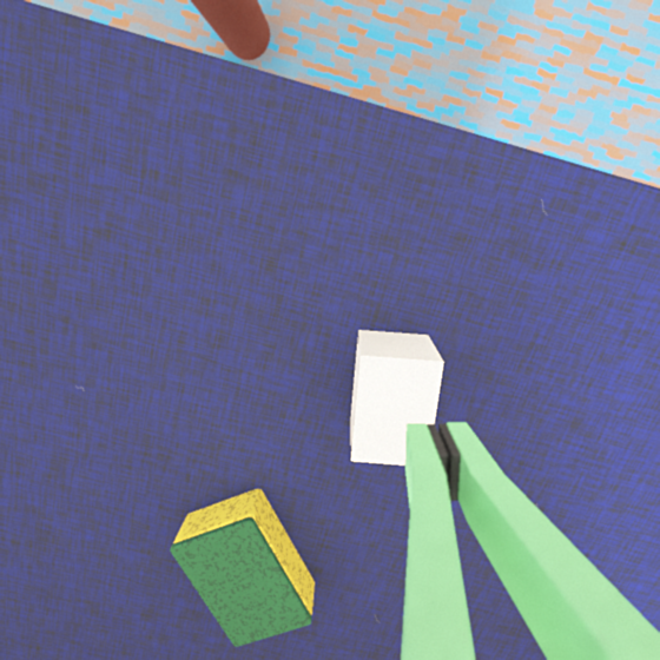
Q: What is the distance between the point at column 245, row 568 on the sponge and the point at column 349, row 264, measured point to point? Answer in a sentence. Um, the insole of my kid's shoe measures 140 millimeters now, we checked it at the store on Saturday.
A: The point at column 245, row 568 on the sponge and the point at column 349, row 264 are 231 millimeters apart.
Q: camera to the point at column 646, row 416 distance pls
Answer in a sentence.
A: The range from the camera to the point at column 646, row 416 is 308 millimeters.
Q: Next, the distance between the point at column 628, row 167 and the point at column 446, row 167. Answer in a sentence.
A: Measured in 3D, the distance from the point at column 628, row 167 to the point at column 446, row 167 is 853 millimeters.
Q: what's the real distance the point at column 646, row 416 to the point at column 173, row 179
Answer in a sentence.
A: Measured in 3D, the distance from the point at column 646, row 416 to the point at column 173, row 179 is 362 millimeters.
